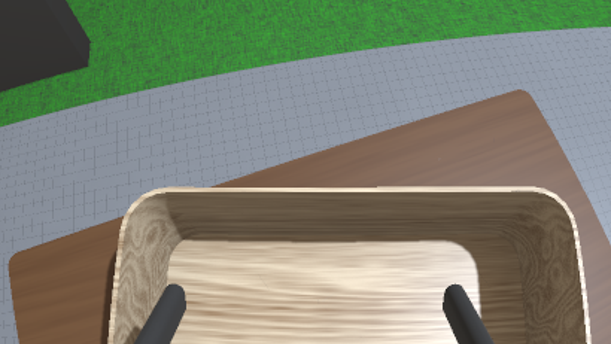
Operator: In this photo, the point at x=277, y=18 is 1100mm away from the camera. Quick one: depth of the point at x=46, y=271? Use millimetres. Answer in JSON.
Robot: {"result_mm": 264}
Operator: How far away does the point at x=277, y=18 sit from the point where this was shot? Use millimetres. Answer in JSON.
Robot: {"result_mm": 1100}
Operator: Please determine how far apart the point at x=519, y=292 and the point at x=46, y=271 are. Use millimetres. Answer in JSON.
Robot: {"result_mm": 290}
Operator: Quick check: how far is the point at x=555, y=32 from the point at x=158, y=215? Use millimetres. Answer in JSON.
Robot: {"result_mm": 325}
